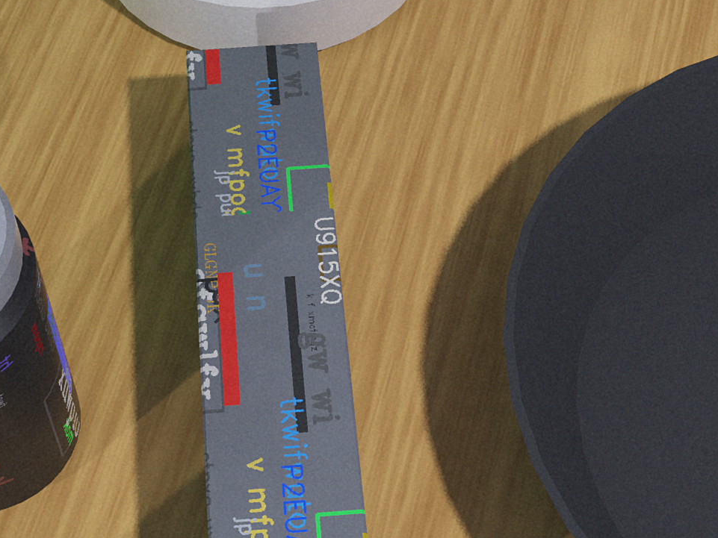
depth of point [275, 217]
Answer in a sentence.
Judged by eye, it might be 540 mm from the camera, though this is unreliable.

Point [275, 217] sits 495 mm from the camera.

